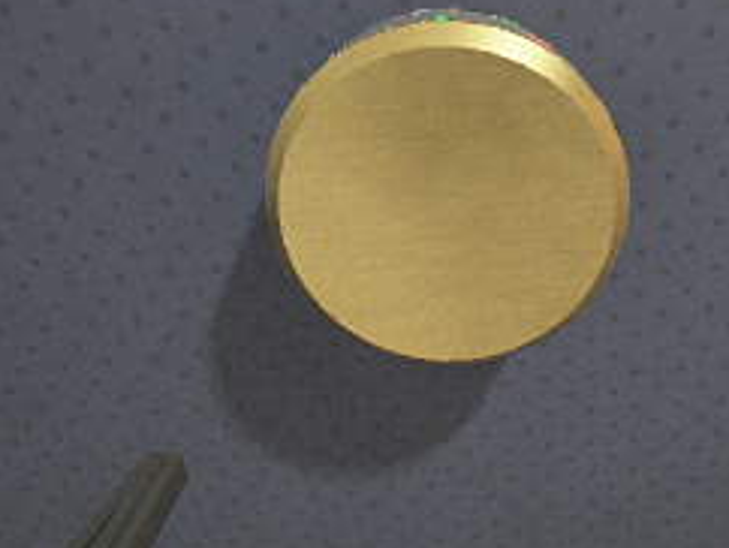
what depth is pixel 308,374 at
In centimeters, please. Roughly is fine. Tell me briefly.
21 centimeters.
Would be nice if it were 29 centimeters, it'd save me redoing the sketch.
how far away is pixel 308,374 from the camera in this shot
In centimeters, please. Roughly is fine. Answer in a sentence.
Its depth is about 21 centimeters.
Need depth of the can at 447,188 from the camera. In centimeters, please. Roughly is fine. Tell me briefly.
Approximately 14 centimeters.
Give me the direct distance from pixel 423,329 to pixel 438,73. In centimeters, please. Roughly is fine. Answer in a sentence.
That's roughly 6 centimeters.
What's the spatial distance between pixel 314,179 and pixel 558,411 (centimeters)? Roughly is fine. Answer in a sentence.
It comes to 12 centimeters.
